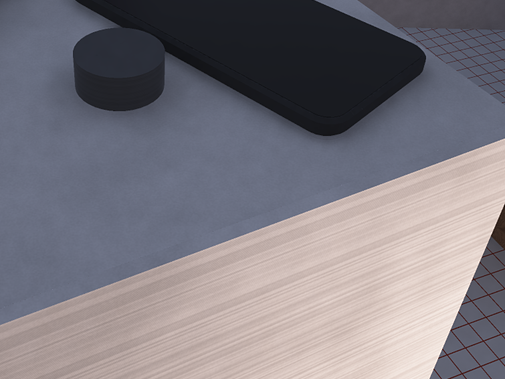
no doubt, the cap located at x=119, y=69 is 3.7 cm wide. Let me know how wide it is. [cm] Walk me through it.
Actual size = 3.7 cm, as given
Answer: 3.7 cm
